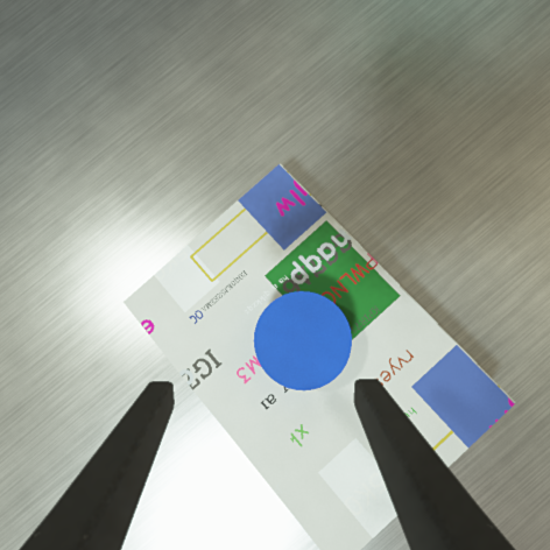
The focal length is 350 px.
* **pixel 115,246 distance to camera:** 25.2 cm.
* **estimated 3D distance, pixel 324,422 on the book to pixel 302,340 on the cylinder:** 5.2 cm.
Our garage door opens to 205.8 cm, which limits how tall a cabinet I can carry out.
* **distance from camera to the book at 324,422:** 19.4 cm.
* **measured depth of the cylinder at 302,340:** 17.9 cm.
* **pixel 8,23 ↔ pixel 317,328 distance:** 35.4 cm.
